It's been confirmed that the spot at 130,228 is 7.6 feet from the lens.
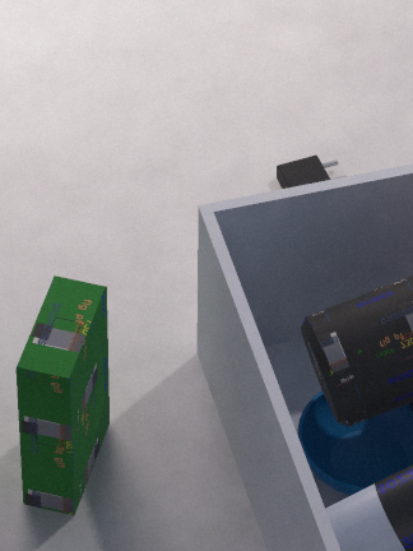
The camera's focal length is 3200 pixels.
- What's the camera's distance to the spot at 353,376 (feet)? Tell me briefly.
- That's 6.8 feet.
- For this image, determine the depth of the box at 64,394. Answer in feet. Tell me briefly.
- Depth: 6.7 feet.
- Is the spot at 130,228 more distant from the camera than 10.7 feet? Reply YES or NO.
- NO
